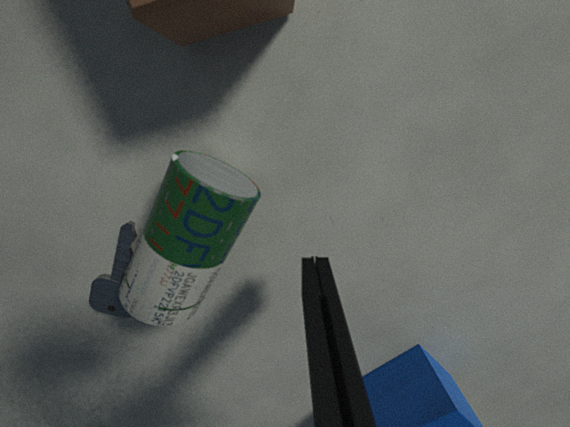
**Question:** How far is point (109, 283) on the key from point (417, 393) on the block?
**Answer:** 16.4 centimetres.

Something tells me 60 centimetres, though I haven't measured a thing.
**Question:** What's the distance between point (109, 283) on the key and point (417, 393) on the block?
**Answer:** 16.4 centimetres.

